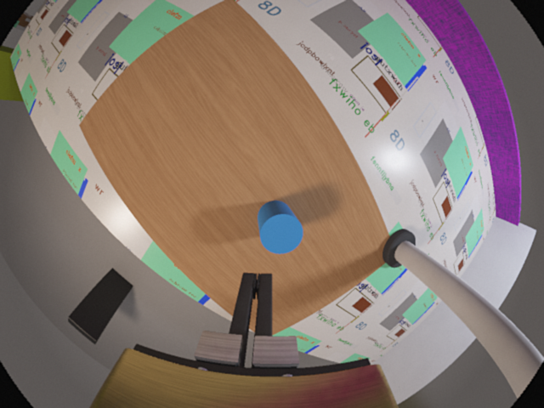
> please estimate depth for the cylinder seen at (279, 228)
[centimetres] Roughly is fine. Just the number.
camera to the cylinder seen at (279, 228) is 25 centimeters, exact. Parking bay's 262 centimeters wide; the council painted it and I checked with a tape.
25
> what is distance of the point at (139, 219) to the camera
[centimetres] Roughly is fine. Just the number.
30
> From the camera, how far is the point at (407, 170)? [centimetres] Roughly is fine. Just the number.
33
